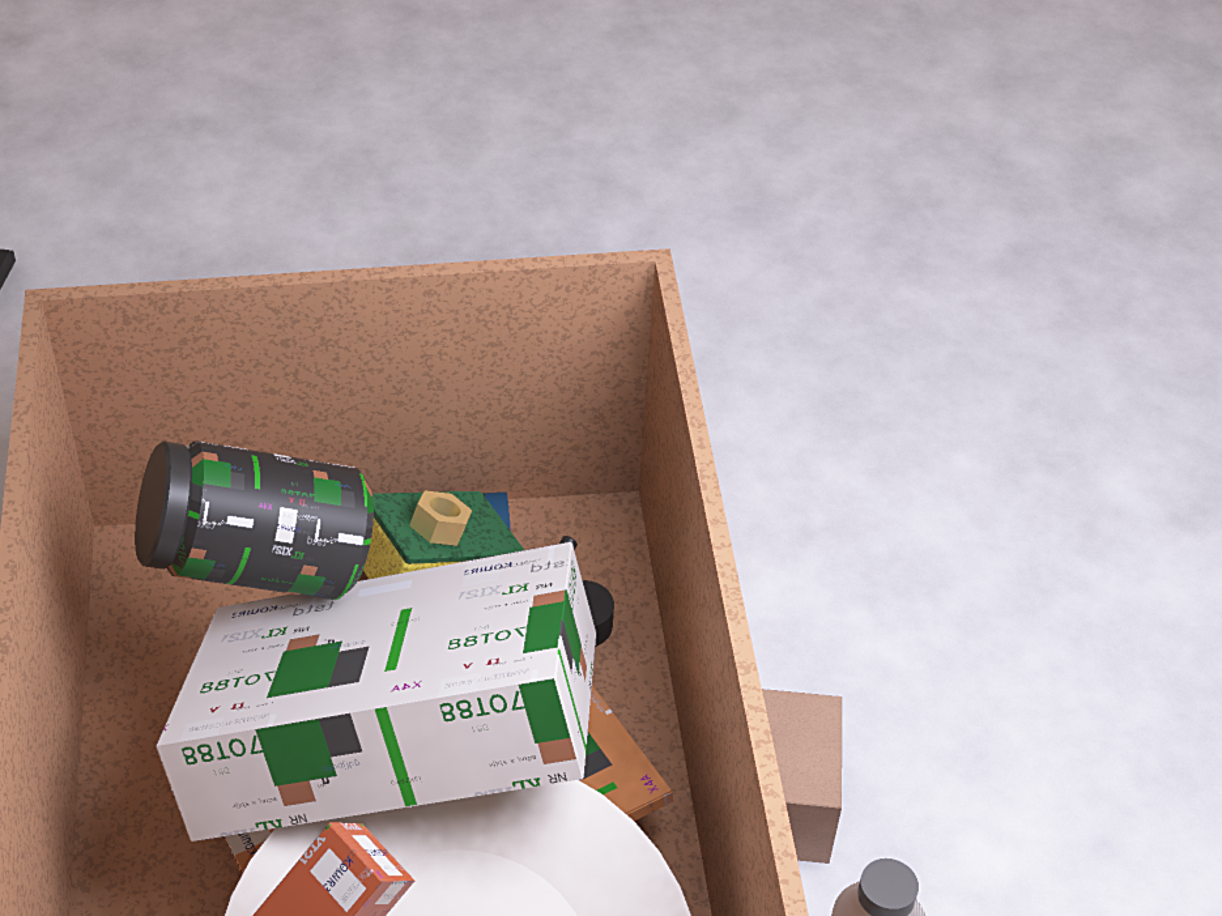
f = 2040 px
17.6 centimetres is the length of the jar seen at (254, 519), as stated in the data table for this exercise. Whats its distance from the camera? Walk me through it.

Real size: about 17.6 cm (your figure)
Opposite edges: (139, 500), (370, 539)
Size in pixels = sqrt((370 - 139)^2 + (539 - 500)^2) = 234 px
Depth = focal length * real size / size in pixels = 2040 * 17.6 / 234 = 153.4 cm
